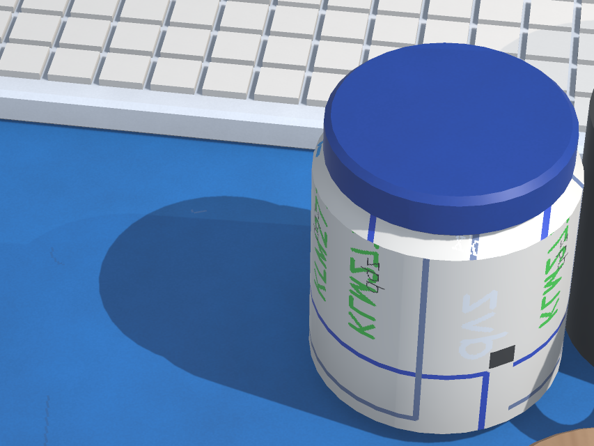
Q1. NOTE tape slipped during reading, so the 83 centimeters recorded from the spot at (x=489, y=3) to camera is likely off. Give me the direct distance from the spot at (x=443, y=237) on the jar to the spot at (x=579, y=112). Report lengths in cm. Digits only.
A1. 16.5

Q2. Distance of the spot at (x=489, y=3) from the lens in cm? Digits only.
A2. 81

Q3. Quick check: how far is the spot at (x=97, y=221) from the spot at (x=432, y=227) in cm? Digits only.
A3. 17.1

